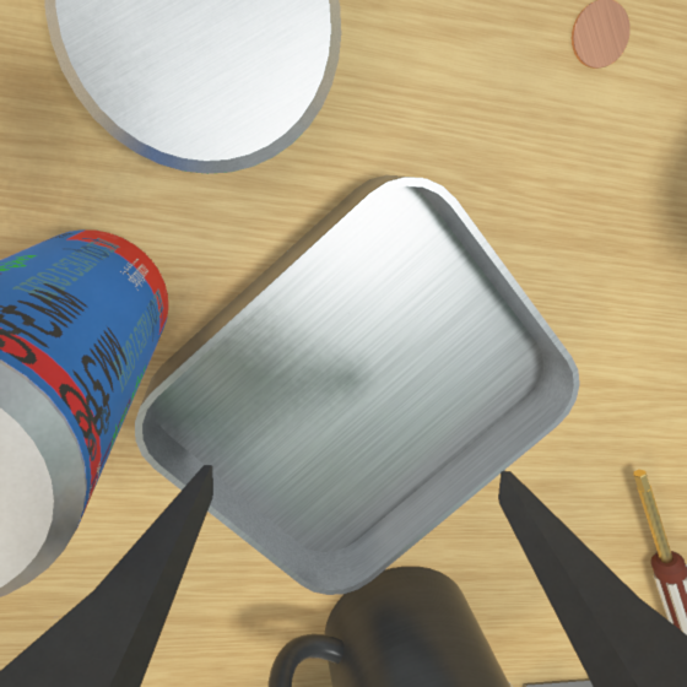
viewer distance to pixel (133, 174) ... 20 cm
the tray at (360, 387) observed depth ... 24 cm
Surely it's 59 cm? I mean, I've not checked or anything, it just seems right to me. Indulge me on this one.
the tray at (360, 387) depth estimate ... 24 cm
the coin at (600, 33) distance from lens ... 21 cm
